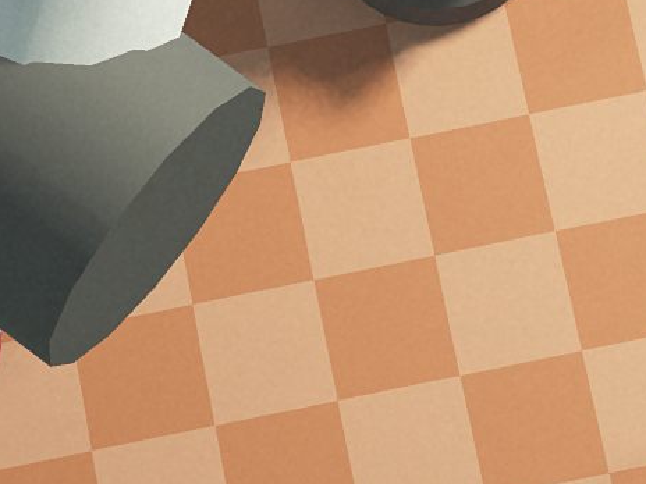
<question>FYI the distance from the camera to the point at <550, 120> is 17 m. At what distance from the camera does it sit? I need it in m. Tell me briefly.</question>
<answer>About 0.977 m, going by the photo. Is 17 m a typo?</answer>
